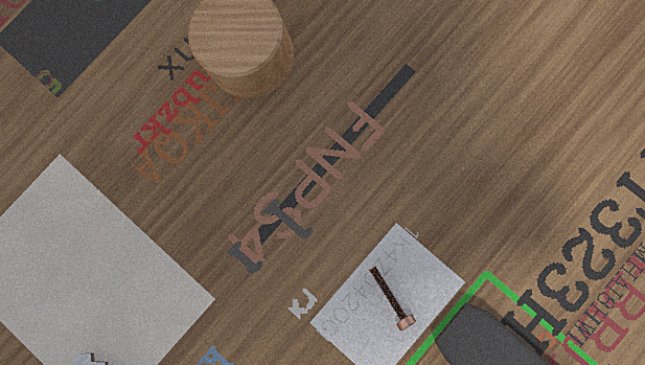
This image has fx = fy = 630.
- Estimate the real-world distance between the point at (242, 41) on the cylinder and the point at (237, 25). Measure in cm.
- 0.5 cm
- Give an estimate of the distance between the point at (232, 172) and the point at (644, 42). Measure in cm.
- 14 cm
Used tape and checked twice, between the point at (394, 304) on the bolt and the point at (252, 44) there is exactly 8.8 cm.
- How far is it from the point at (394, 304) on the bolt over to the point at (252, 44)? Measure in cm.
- 8.8 cm
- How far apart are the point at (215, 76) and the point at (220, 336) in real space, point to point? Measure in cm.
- 7.9 cm
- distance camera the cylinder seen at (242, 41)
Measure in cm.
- 18.8 cm
